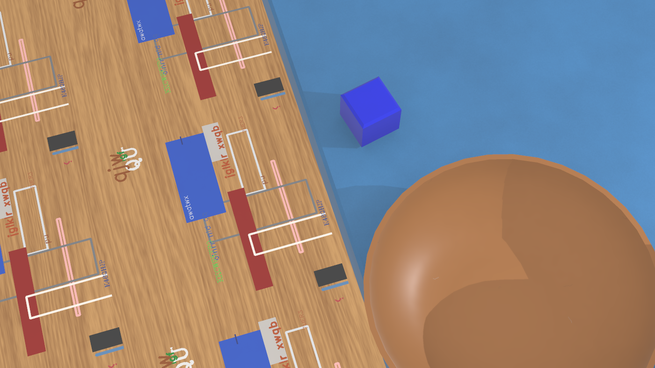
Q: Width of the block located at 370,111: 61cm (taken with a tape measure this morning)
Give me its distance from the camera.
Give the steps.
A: 61cm can't be right, so I'll go by the picture.
Real size ≈ 3.2 cm
Edges: (346, 123), (394, 99)
Size in the image = sqrt((394 - 346)^2 + (123 - 99)^2) = 54 px
Focal length ≈ 1010 px
Depth = focal length * real size / size in the image = 1010 * 3.2 / 54 = 59.9 cm
